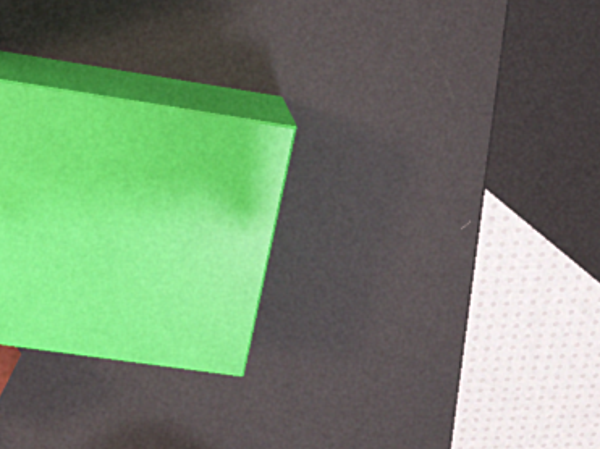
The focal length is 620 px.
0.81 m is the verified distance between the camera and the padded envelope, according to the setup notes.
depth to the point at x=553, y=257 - 1.18 m
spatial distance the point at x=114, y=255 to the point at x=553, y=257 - 1.11 m
